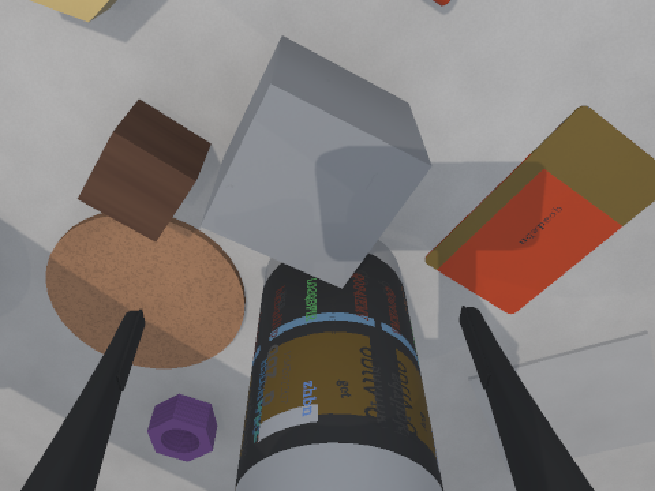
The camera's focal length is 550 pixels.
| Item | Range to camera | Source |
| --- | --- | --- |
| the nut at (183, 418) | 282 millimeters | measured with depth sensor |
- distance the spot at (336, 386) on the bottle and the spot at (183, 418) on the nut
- I get 152 millimeters.
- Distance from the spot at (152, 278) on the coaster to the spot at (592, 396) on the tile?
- 227 millimeters
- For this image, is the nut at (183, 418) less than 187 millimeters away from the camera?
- No
